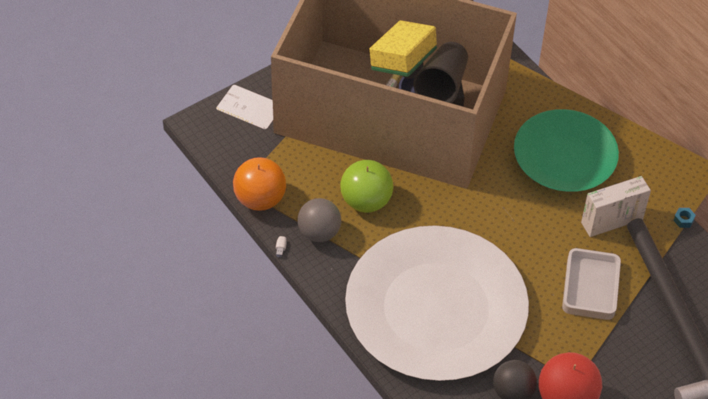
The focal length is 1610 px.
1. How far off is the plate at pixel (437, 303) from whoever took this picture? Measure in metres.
The camera is separated from the plate at pixel (437, 303) by 2.21 m.
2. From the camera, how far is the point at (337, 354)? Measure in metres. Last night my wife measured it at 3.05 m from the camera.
Along the camera's viewing axis, the point at (337, 354) is 3.05 m out.
